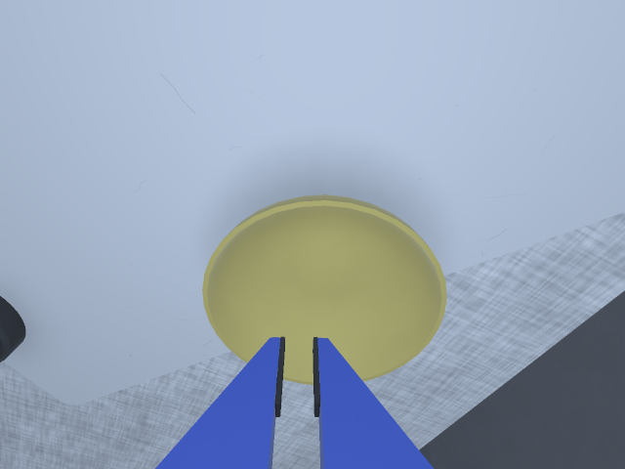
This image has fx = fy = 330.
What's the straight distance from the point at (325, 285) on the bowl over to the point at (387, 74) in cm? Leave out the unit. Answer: 14.7
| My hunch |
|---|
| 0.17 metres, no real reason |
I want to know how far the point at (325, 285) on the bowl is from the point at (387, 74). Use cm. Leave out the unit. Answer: 14.7
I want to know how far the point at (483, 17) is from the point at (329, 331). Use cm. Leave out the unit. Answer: 21.9
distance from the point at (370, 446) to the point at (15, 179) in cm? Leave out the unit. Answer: 27
